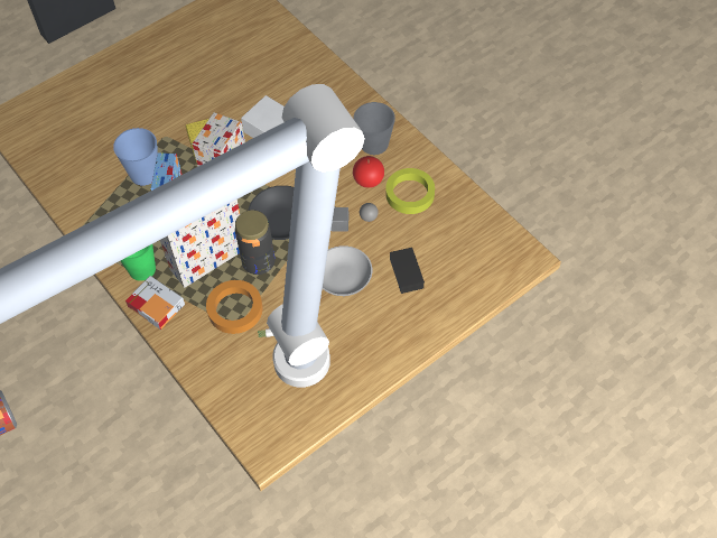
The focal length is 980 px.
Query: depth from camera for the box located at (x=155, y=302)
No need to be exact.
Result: Around 6 ft.
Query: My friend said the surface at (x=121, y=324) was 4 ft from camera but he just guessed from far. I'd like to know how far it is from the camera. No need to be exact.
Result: 10 ft, roughly.
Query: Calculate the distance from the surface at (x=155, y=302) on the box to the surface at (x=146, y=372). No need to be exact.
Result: Roughly 3 ft in a straight line.
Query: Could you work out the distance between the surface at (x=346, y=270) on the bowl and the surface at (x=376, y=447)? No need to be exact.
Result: It's about 3 ft.
